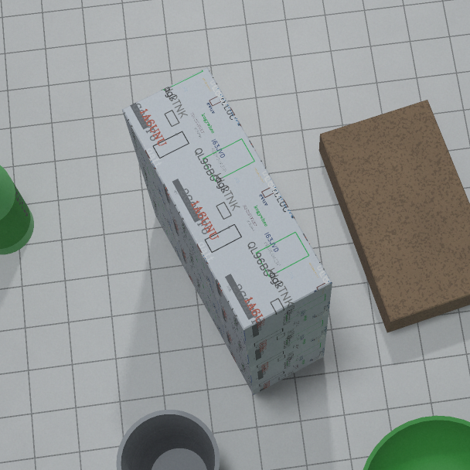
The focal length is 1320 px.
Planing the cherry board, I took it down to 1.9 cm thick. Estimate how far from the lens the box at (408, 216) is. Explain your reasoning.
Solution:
True size ≈ 15.4 cm
Edge pixels: (373, 117), (446, 312)
Apparent size = √((446 − 373)² + (312 − 117)²) = 208 px
Depth = focal length × true size / apparent size = 1320 × 15.4 / 208 = 97.7 cm
